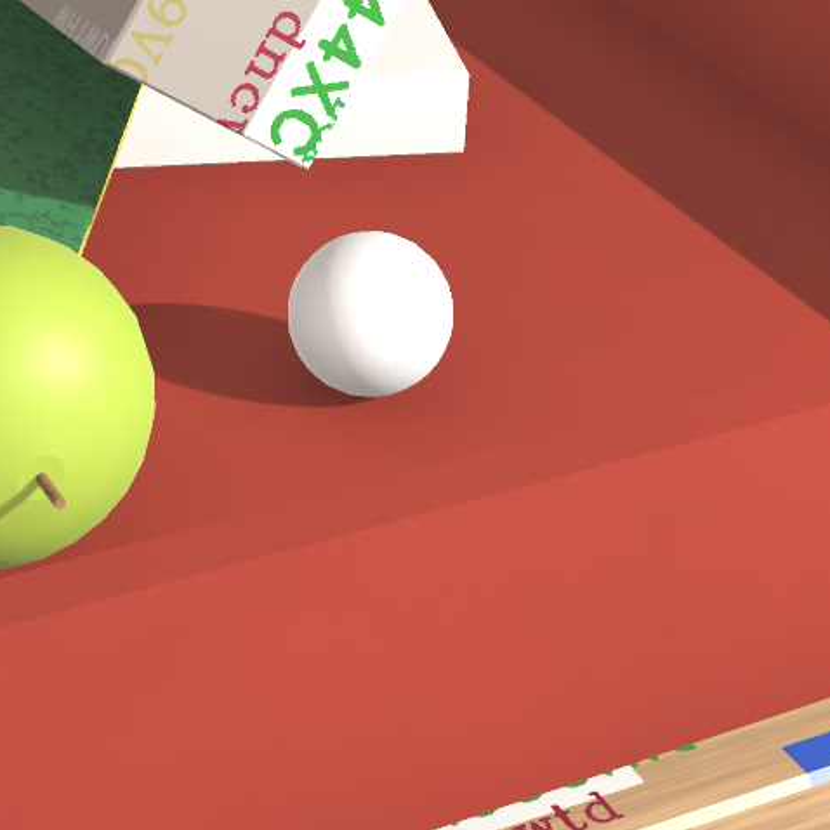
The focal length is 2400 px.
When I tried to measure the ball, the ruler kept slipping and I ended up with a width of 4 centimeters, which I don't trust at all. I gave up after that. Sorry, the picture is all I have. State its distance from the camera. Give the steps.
Actual size ≈ 3.9 cm
Endpoints: (312, 255), (428, 372)
Size in the image = √((428 - 312)² + (372 - 255)²) = 165 px
Distance from the camera = focal length · actual size / size in the image = 2400 · 3.9 / 165 = 56.7 cm
